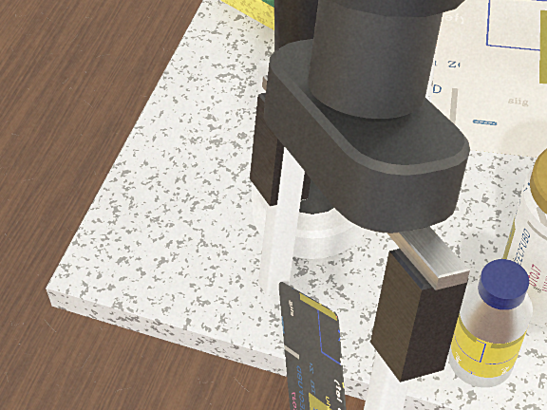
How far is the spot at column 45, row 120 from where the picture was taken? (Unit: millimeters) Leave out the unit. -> 1703
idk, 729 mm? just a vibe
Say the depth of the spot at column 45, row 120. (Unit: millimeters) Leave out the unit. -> 1703
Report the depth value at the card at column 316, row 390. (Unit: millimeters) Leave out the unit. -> 446
